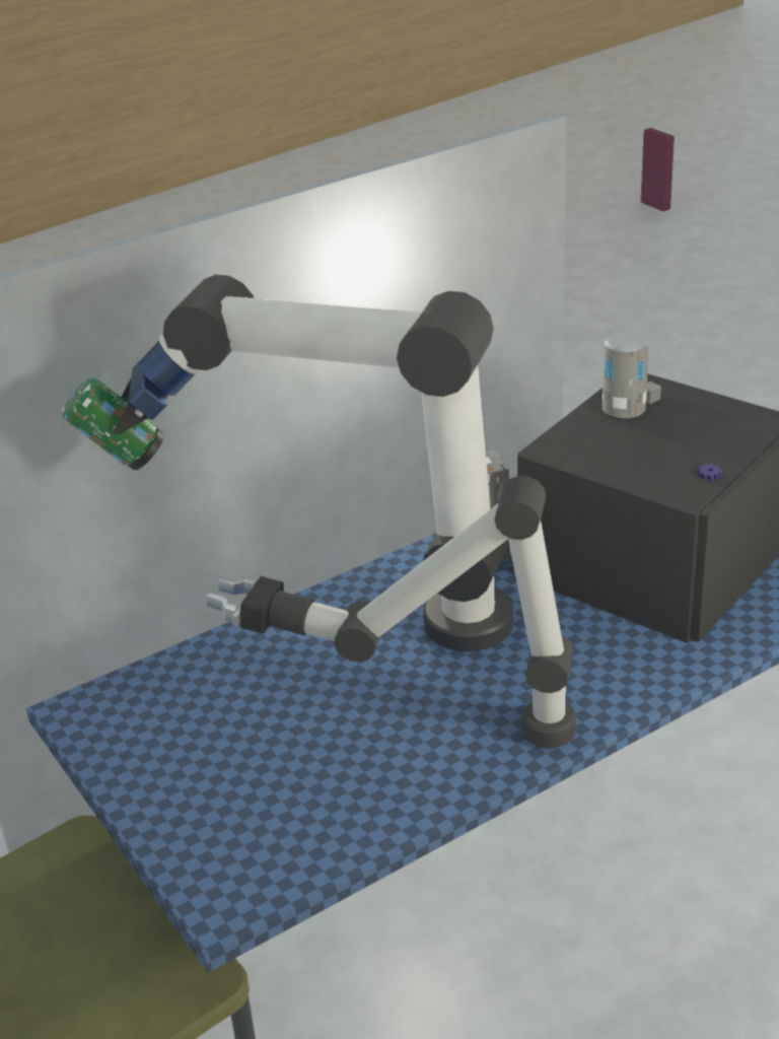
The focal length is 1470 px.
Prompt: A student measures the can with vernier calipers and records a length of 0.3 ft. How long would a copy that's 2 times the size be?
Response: Going by the figure you gave, it's 0.6 ft.

